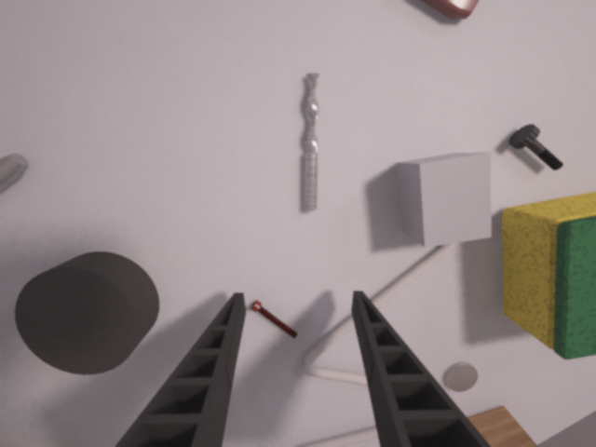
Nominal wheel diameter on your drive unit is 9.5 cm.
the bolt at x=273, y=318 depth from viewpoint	15.8 cm
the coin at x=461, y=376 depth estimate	17.2 cm
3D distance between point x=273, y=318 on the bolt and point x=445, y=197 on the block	10.6 cm
